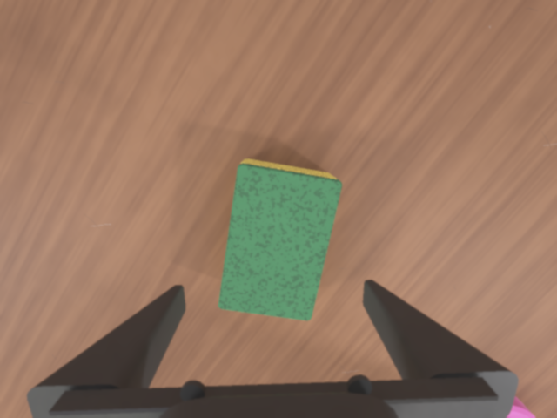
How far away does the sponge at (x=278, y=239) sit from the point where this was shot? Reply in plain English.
Measured from the camera, the sponge at (x=278, y=239) is 18.6 cm away.
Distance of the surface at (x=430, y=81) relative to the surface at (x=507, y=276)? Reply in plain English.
The segment joining the surface at (x=507, y=276) and the surface at (x=430, y=81) has a length of 16.9 cm.
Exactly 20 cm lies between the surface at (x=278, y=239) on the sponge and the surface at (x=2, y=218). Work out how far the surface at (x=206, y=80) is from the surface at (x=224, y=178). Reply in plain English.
Straight-line distance, the surface at (x=206, y=80) to the surface at (x=224, y=178): 6.5 cm.
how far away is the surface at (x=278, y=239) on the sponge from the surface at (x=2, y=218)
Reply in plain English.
Going straight from the surface at (x=278, y=239) on the sponge to the surface at (x=2, y=218) covers 20 cm.
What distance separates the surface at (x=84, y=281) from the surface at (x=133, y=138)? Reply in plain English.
In the real scene, the surface at (x=84, y=281) and the surface at (x=133, y=138) are separated by 11.7 cm, point to point.
